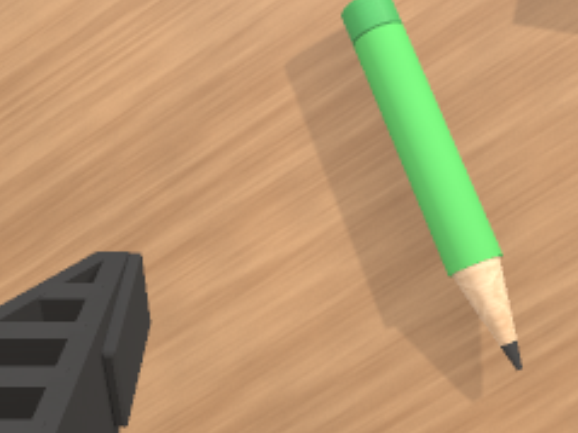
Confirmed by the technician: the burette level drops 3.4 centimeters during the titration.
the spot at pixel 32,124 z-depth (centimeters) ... 32.3
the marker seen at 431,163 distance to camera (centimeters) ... 26.4
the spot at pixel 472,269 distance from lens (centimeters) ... 25.9
